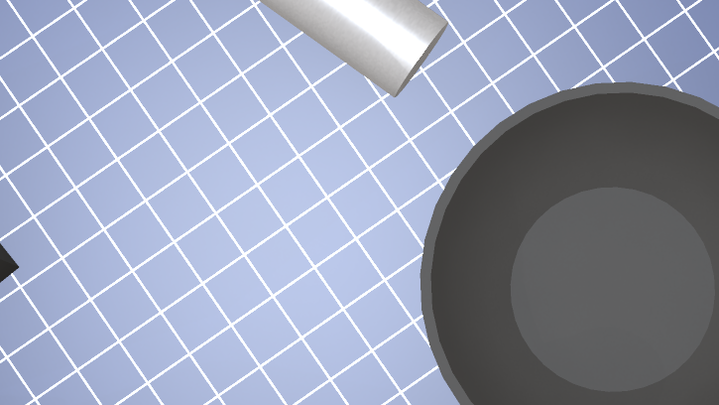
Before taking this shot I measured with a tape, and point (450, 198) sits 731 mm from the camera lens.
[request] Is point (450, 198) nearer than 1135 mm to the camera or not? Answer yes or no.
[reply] Yes.
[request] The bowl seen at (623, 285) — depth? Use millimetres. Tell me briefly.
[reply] The depth is 760 mm.
